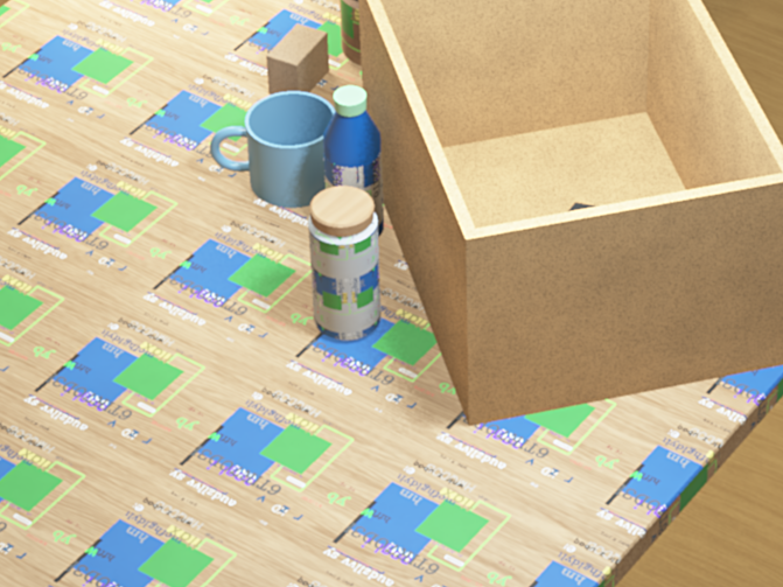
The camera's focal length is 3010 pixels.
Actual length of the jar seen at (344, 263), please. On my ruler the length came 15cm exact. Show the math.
True size = 15.0 cm (your figure)
Answer: 15.0 cm
